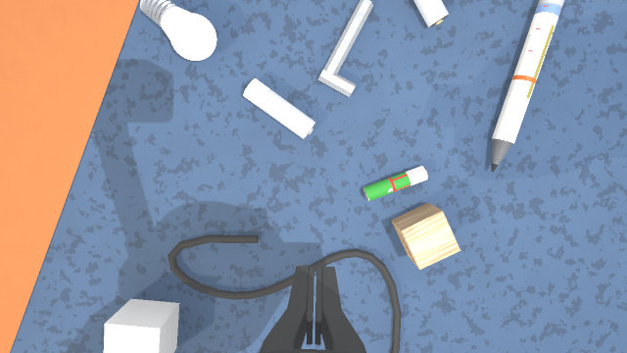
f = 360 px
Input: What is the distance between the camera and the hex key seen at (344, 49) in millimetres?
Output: 237 mm
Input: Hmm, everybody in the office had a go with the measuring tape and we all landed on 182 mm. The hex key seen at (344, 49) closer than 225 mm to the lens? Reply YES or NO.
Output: YES
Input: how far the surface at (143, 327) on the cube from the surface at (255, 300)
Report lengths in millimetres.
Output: 57 mm
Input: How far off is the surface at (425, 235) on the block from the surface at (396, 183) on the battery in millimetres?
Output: 30 mm
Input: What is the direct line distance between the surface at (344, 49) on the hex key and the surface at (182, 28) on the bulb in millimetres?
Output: 78 mm
